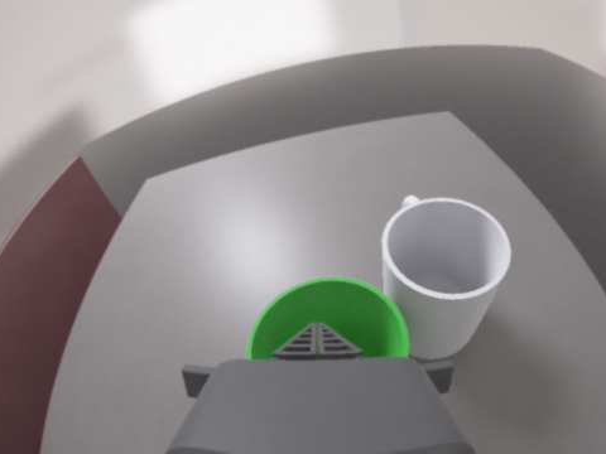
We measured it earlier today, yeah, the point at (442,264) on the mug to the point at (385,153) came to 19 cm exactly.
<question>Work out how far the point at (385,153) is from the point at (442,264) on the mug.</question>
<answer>19 cm</answer>
